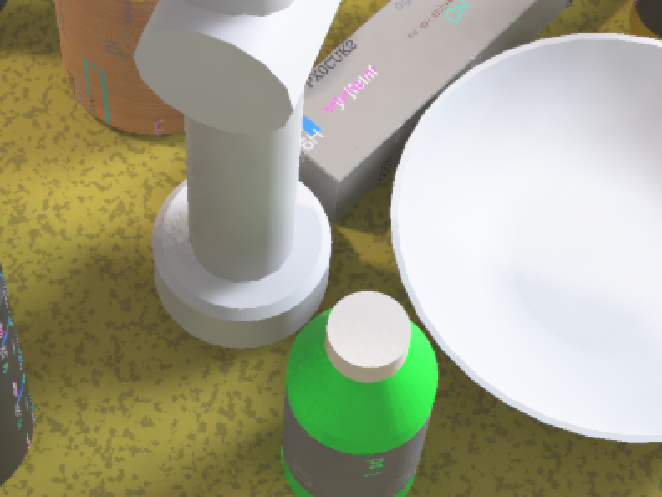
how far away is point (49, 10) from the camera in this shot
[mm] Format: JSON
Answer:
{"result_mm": 877}
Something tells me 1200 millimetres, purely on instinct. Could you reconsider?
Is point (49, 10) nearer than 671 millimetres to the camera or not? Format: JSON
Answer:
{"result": false}
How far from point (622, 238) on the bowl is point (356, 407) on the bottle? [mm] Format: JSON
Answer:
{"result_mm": 197}
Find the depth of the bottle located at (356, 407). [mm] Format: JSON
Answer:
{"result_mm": 686}
